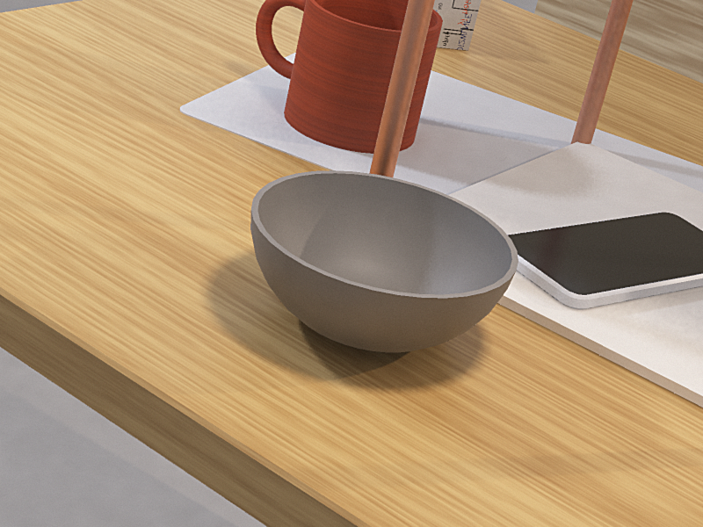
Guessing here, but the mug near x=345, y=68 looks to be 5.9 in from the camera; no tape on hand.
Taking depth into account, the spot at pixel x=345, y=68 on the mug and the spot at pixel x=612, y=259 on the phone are 7.6 in apart.
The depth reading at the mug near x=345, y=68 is 35.2 in.
